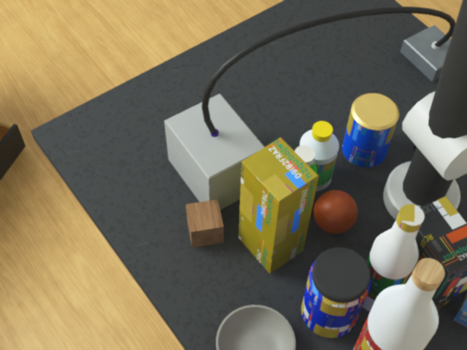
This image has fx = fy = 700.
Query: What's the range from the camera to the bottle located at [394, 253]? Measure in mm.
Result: 884 millimetres.
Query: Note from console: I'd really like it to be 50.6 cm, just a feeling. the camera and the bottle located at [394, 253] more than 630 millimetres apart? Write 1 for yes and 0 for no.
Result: 1
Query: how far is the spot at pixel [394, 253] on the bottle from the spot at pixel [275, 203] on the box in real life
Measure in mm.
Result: 163 millimetres.
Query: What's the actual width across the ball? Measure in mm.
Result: 64 millimetres.
